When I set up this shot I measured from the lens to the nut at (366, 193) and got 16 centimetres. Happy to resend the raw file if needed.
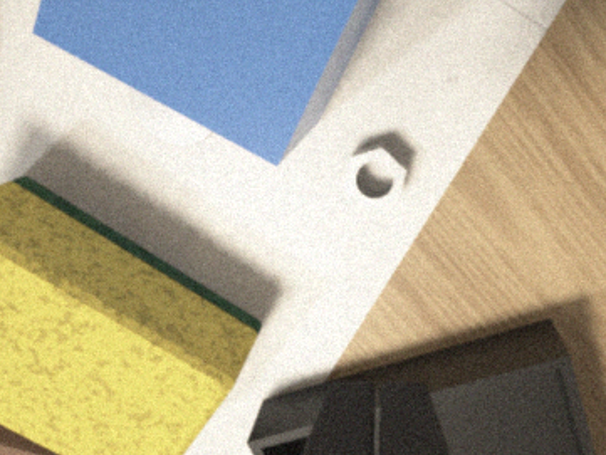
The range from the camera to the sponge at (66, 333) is 15 centimetres.
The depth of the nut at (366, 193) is 16 centimetres.
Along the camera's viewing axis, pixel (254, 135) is 11 centimetres out.
